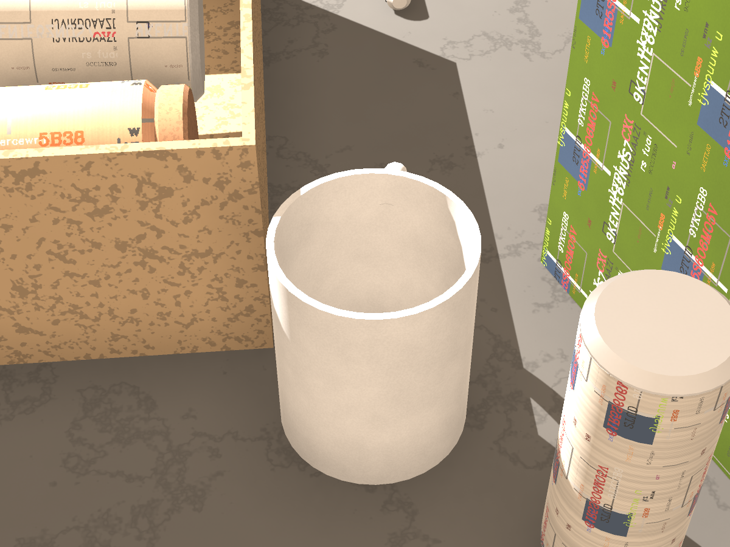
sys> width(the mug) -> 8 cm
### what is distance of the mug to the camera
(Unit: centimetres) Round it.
46 cm

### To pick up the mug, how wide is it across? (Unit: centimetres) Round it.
8 cm

